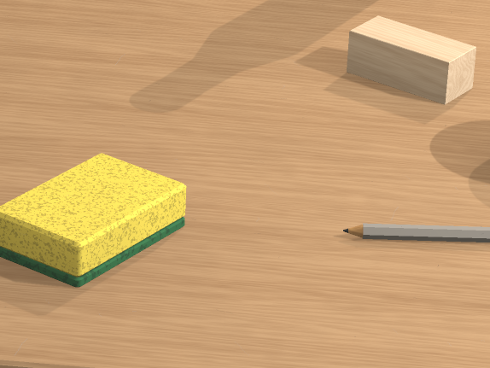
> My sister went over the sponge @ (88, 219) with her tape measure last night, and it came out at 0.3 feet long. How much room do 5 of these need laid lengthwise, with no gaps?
1.5 feet
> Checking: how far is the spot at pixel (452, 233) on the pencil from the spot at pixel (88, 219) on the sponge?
0.6 feet
